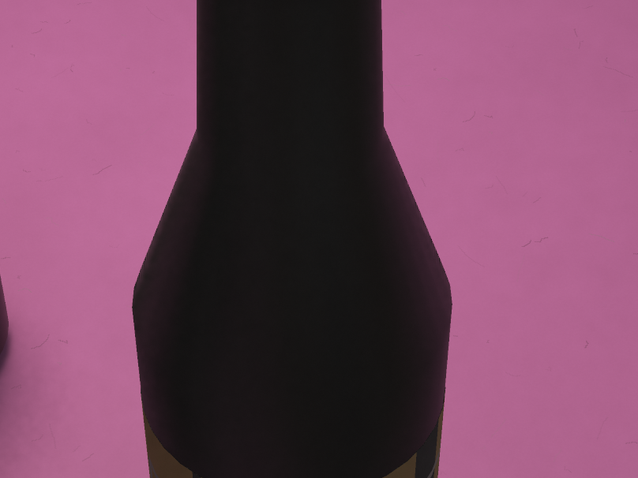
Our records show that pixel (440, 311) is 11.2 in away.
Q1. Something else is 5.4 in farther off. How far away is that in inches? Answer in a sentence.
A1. That comes to 16.6 in.

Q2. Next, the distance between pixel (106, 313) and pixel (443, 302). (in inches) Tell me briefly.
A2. Straight line: 8.6 in.

